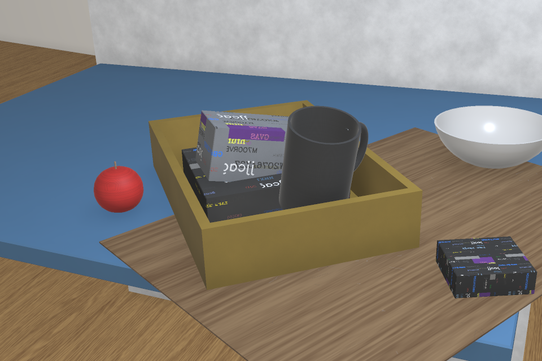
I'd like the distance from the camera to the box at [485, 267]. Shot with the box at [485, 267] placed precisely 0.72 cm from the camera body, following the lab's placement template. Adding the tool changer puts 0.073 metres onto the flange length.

0.72 cm can't be right. It looks like about 0.718 metres.

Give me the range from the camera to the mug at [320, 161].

0.747 metres

